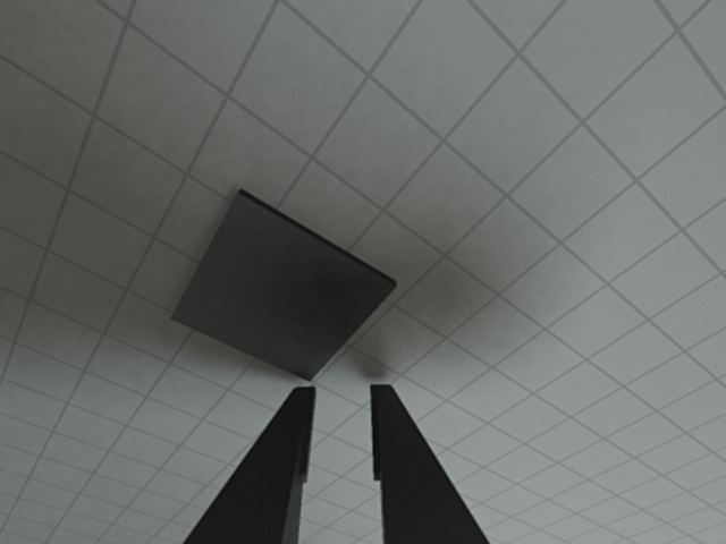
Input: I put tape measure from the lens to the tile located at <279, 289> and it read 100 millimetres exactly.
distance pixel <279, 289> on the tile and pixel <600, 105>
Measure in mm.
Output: roughly 85 millimetres
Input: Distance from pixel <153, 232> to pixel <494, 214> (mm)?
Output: roughly 85 millimetres
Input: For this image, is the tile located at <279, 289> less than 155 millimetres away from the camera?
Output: yes
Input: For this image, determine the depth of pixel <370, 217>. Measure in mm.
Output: roughly 91 millimetres
